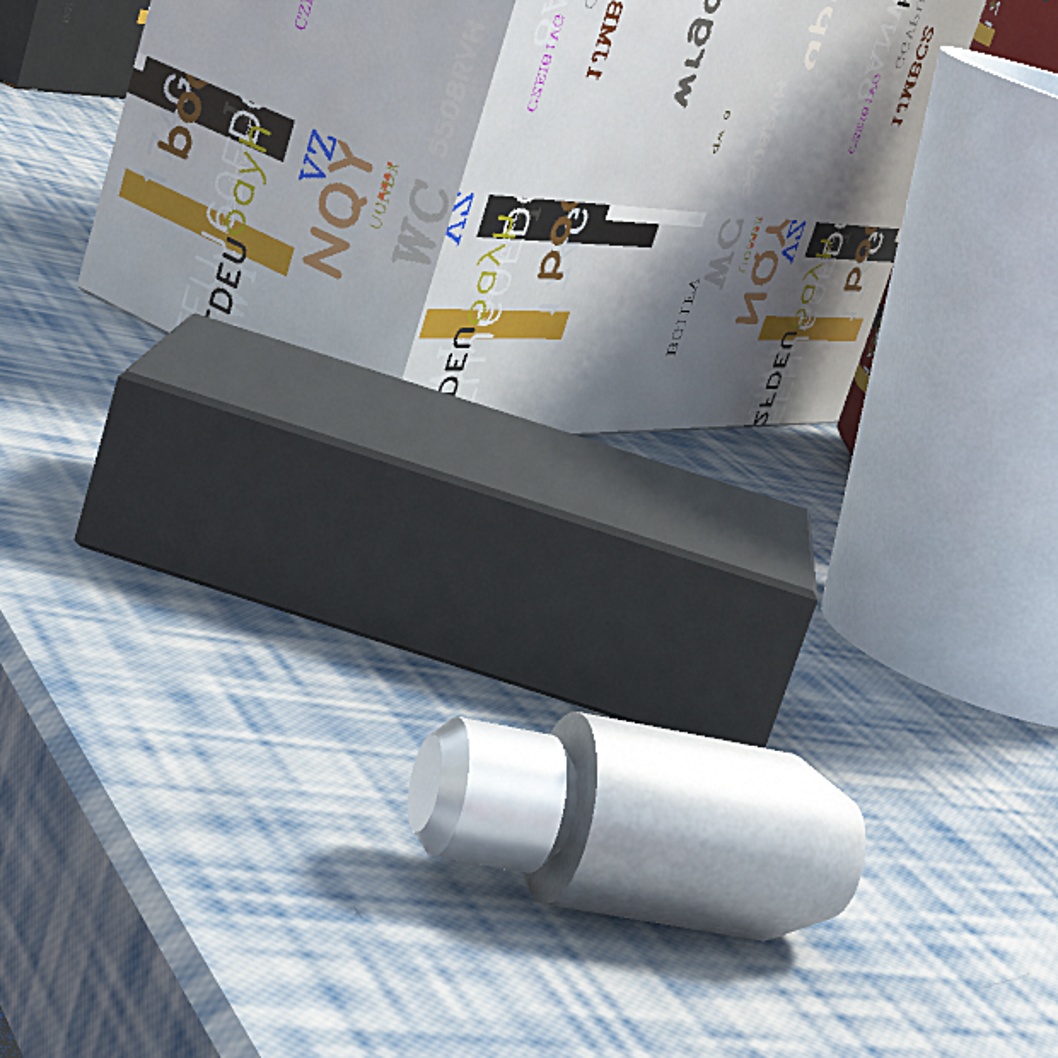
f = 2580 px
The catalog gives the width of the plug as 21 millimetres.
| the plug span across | 21 millimetres |
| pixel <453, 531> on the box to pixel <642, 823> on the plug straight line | 80 millimetres |
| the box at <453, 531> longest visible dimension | 100 millimetres |
